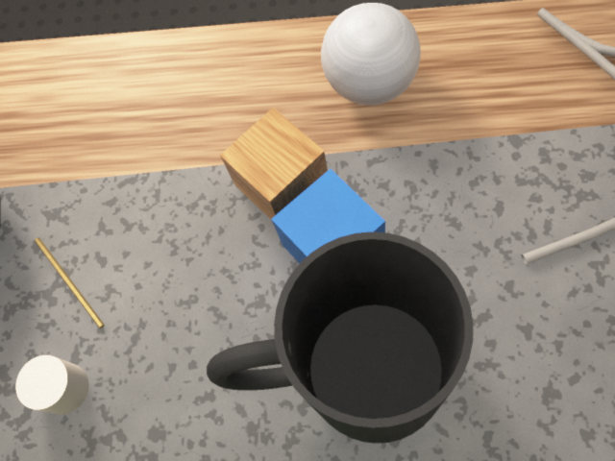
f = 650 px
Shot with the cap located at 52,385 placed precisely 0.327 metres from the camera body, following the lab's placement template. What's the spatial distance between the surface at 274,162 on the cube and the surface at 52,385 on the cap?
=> 0.158 metres
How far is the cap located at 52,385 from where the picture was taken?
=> 0.327 metres
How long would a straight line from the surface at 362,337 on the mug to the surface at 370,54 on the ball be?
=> 0.15 metres
